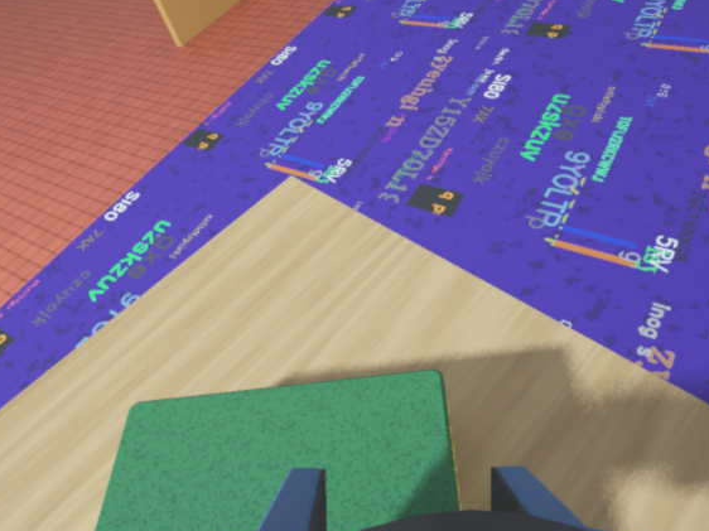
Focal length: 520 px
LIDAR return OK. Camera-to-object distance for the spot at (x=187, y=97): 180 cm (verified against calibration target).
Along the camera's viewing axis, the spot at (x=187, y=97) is 180 cm out.
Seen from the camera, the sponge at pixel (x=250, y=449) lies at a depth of 14 cm.
